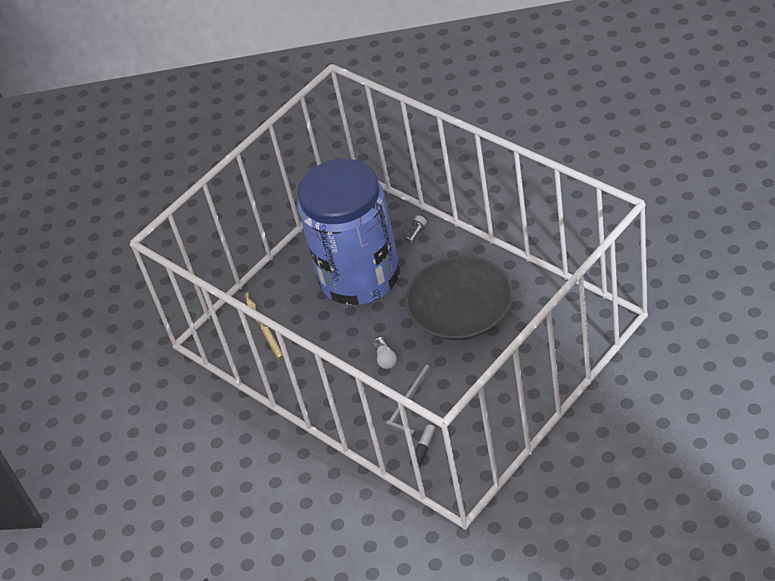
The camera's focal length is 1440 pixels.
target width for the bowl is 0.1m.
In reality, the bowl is 0.11m wide.
